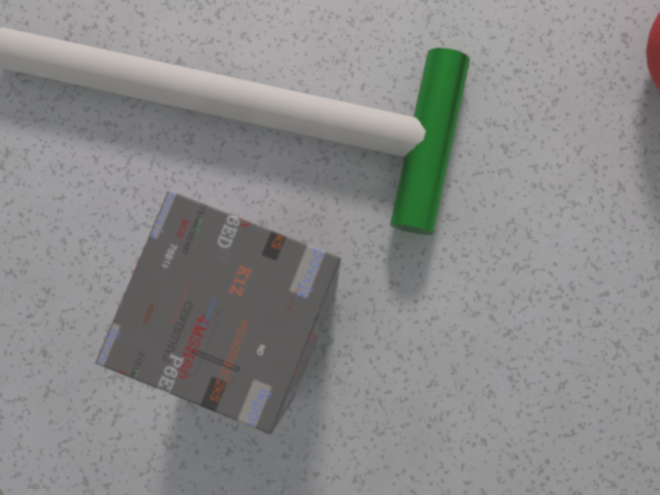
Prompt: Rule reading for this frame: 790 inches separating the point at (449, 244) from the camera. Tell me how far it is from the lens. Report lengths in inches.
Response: 790 inches can't be right. It looks like about 20.2 inches.

